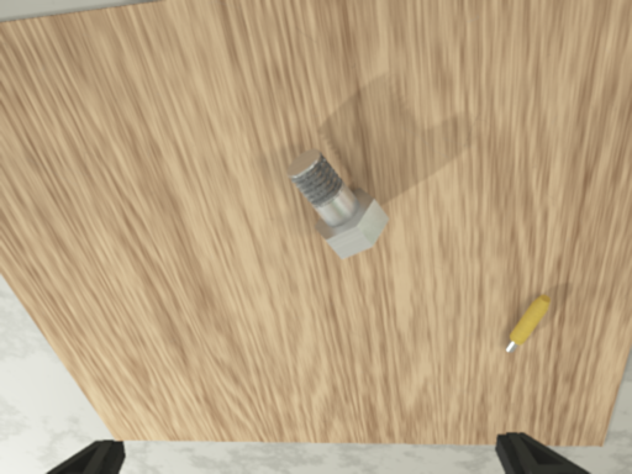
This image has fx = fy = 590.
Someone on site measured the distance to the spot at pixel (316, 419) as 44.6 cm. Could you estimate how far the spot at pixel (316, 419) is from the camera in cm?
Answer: 44.6
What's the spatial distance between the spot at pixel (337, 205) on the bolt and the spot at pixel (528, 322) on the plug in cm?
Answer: 14.4
